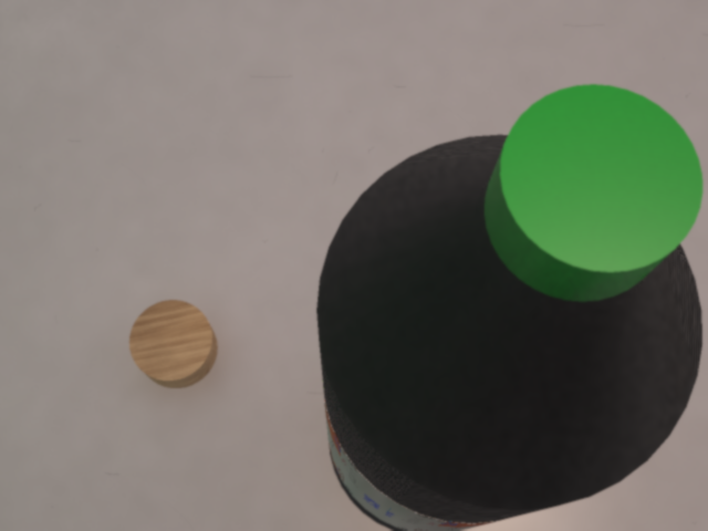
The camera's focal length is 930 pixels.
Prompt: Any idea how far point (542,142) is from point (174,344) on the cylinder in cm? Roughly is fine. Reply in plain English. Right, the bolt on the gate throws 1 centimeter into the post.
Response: Looks like 31 centimeters.

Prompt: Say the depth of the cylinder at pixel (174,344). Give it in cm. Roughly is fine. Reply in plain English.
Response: Approximately 43 centimeters.

